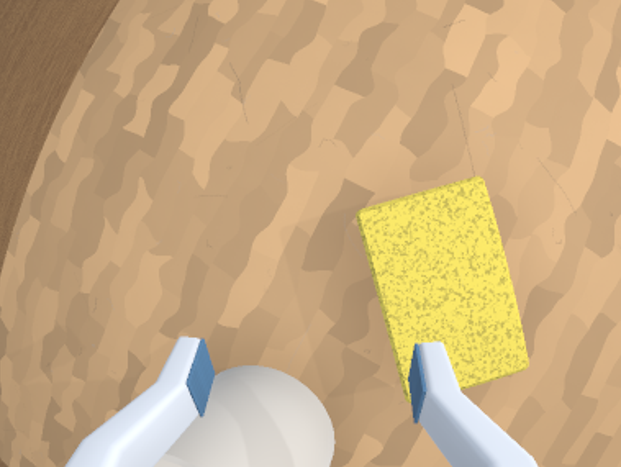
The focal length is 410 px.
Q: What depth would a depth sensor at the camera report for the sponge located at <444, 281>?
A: 0.175 metres
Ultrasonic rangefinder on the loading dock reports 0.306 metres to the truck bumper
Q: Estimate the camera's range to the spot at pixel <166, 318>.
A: 0.24 metres
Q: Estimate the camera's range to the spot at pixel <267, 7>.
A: 0.232 metres
